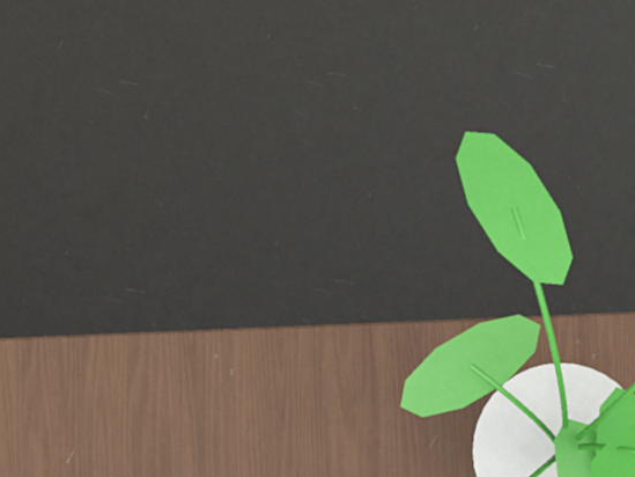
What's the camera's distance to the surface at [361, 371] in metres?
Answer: 2.28m
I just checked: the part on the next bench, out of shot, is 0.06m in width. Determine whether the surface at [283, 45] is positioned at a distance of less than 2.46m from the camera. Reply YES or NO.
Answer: NO
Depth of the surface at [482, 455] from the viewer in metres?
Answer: 2.17m
